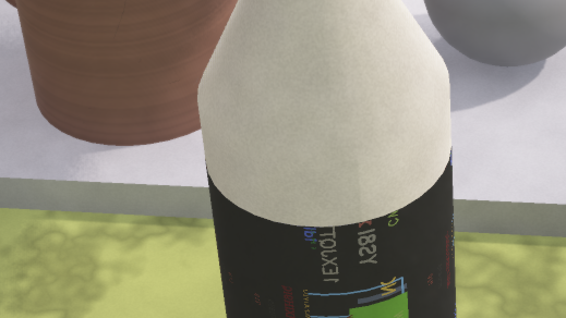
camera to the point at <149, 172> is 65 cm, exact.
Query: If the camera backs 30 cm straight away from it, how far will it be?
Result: That comes to 95 cm.
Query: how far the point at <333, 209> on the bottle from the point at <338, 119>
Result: I get 2.6 cm.
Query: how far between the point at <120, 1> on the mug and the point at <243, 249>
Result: I get 18.1 cm.
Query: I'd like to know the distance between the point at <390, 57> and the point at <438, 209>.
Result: Straight line: 5.1 cm.
